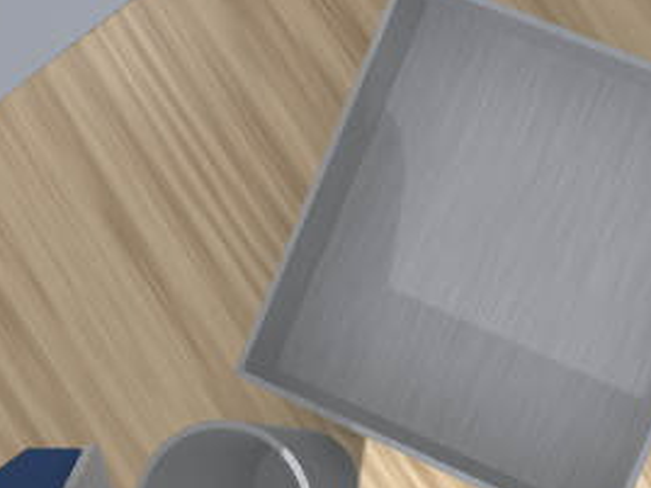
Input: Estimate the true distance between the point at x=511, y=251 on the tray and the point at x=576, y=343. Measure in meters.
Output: about 0.05 m
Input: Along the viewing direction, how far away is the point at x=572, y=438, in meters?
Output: about 0.42 m
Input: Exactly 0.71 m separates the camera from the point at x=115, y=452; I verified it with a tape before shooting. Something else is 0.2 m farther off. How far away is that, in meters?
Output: 0.91 m
